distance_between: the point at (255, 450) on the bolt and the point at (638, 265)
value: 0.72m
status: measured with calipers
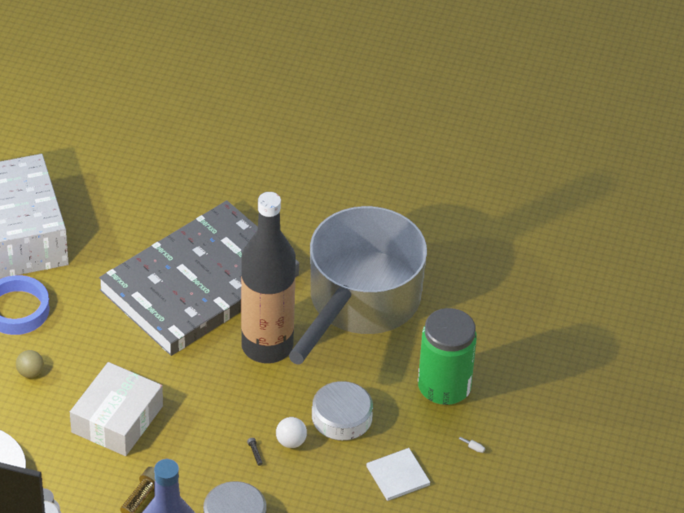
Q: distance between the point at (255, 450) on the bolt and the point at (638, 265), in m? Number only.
0.72
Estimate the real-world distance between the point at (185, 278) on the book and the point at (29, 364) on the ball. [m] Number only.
0.29
